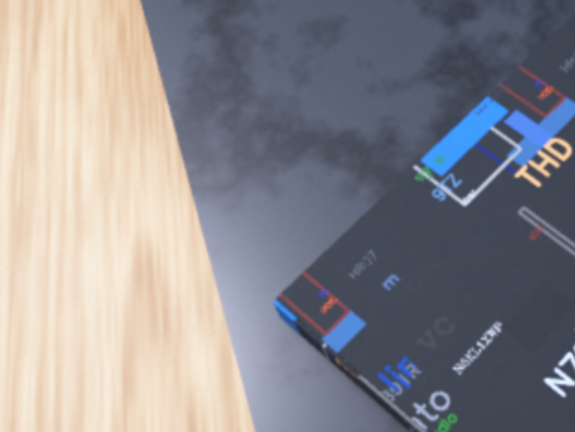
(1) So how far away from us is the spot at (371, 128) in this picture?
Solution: Its depth is about 308 mm.
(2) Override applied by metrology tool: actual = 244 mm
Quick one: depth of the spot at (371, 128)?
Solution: That's given as 244 mm.
